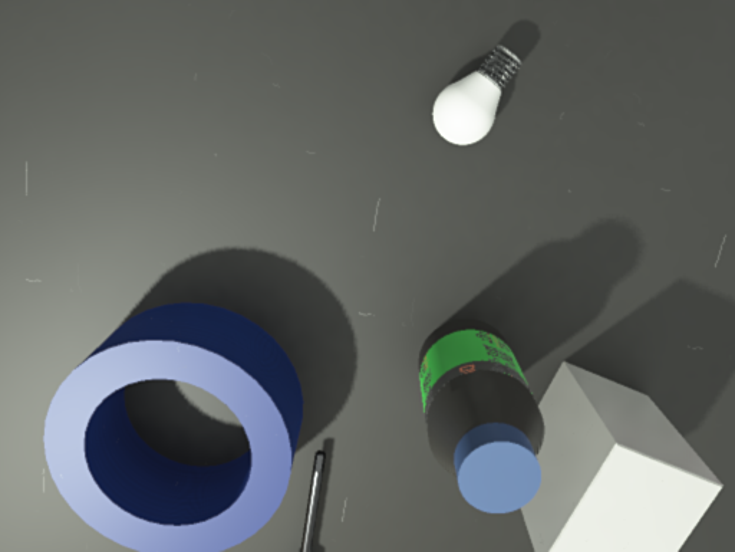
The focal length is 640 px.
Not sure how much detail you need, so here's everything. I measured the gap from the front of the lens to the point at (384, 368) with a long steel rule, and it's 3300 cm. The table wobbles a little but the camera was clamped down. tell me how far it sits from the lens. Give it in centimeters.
About 33 cm, going by the photo. Is 3300 cm a typo?
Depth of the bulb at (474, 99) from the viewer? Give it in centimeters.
26 cm
